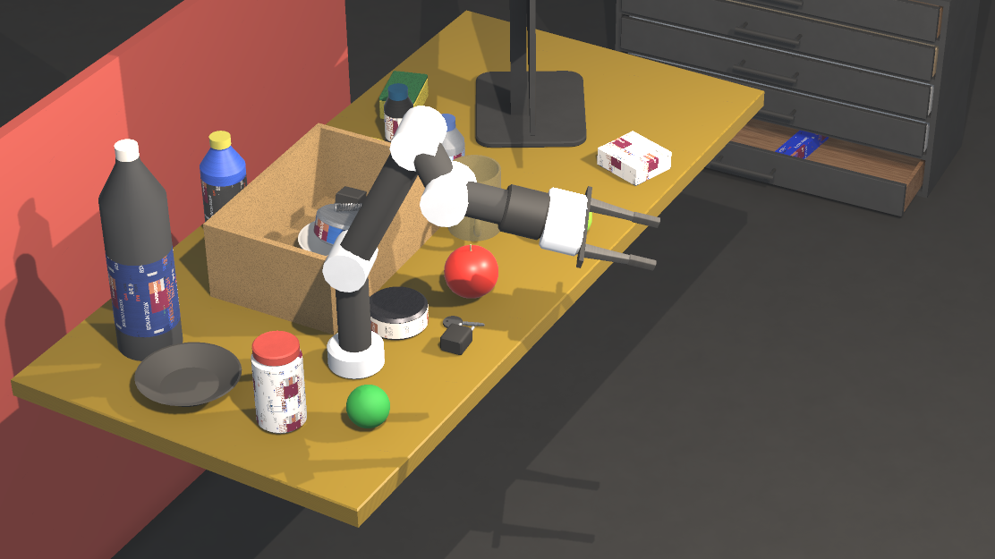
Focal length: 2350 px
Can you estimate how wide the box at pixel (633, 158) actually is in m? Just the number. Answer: 0.09
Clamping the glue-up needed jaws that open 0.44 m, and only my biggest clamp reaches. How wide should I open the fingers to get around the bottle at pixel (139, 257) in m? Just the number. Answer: 0.09
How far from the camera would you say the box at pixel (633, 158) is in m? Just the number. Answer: 3.49
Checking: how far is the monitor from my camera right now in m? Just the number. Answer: 3.61
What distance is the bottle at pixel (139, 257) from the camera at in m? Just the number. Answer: 3.05
